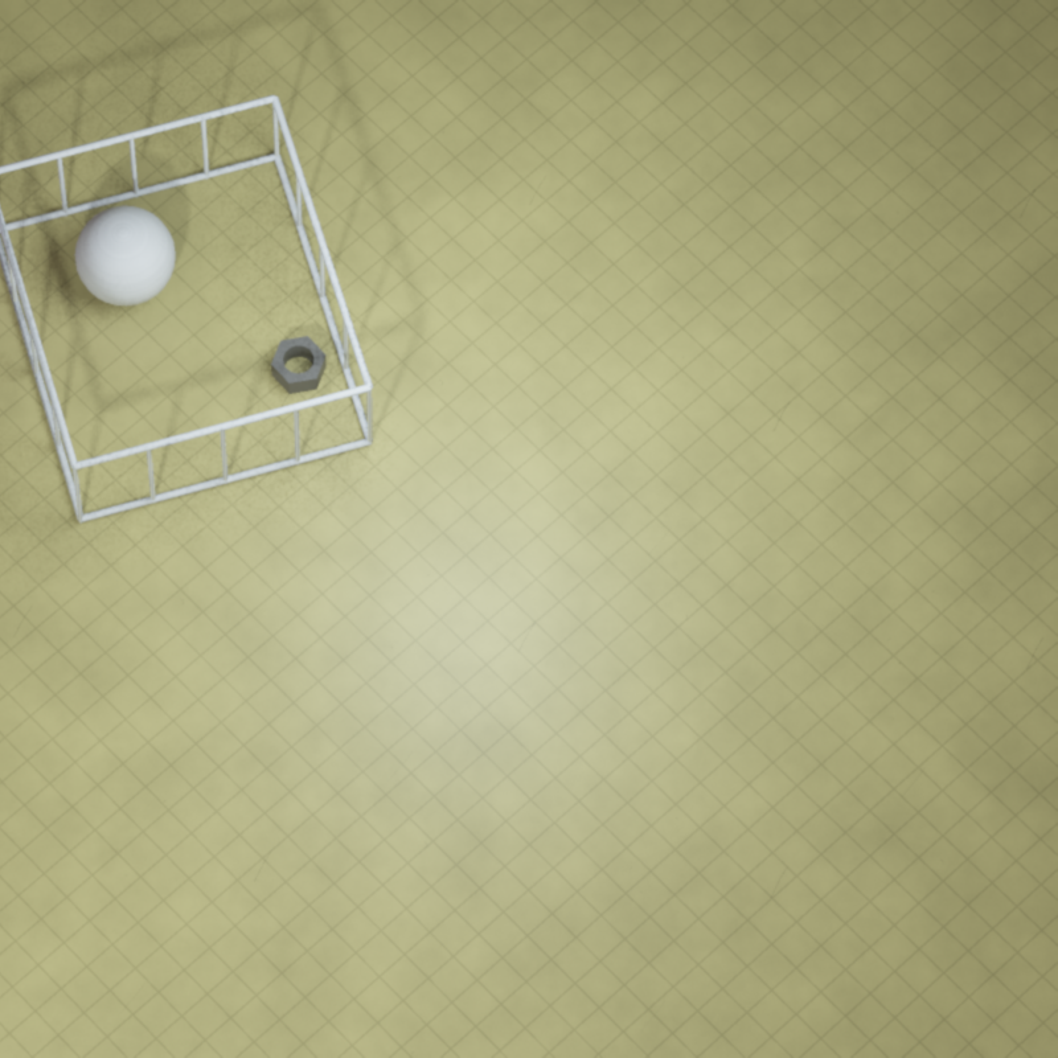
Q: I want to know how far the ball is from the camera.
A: about 365 centimetres
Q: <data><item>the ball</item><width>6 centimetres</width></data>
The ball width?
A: 6 centimetres
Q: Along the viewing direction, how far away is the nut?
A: about 335 centimetres
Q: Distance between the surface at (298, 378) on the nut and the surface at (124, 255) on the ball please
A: about 13 centimetres
